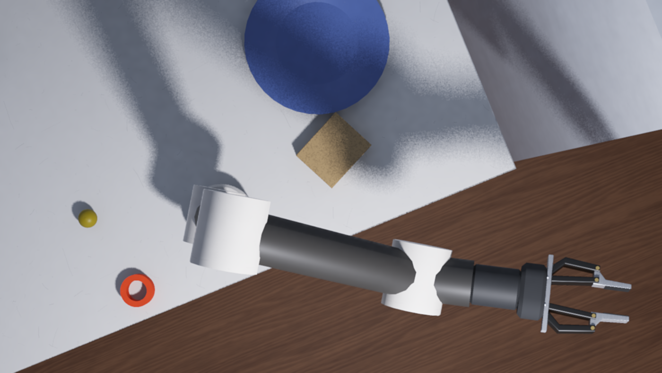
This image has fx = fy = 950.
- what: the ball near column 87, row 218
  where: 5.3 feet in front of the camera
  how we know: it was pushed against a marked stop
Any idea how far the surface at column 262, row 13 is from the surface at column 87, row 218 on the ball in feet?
1.5
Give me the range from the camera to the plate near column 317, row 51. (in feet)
5.4
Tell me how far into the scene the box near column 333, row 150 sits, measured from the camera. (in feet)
5.3
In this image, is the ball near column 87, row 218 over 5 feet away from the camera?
Yes.
